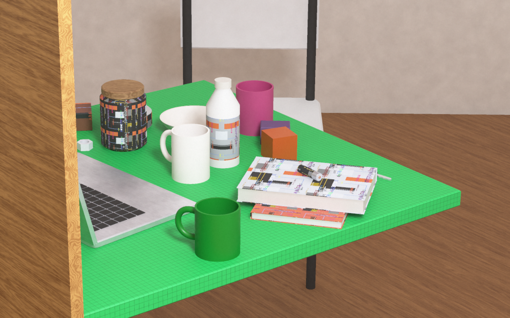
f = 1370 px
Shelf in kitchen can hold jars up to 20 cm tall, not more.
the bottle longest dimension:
16 cm
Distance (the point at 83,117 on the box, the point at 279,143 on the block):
40 cm
